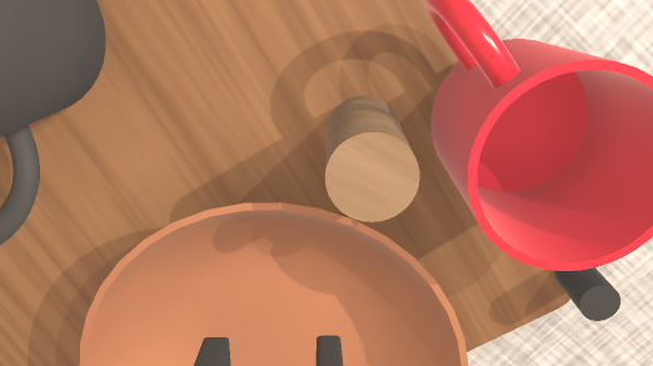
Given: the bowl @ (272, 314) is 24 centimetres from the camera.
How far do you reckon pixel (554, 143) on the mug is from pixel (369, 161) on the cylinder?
9 centimetres
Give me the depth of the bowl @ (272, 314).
24 centimetres
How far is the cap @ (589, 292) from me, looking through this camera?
21 centimetres
